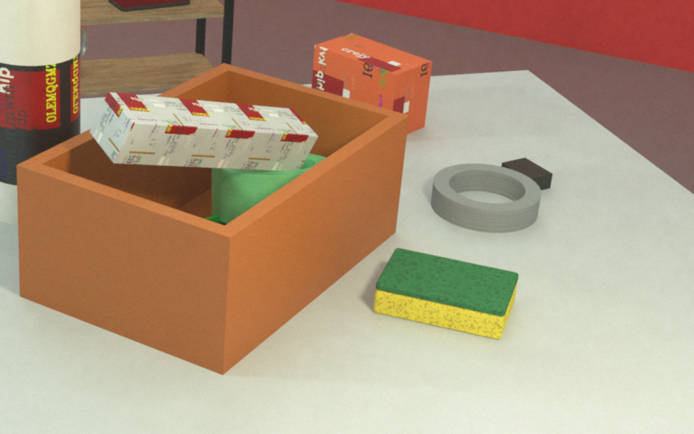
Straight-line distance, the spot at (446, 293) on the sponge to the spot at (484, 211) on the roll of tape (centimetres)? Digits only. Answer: 18.2
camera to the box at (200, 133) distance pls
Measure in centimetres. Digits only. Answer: 111
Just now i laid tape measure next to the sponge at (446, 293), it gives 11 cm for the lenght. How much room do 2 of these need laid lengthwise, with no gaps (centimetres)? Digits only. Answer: 22
